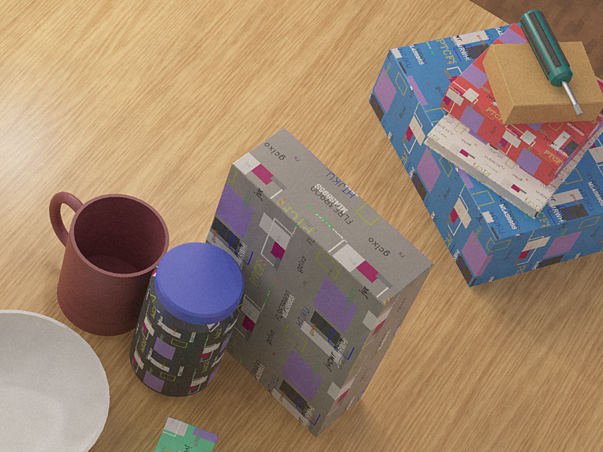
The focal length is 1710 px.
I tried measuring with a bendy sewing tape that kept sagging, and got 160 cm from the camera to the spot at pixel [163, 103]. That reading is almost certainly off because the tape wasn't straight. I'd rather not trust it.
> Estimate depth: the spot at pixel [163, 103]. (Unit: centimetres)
approximately 161 cm
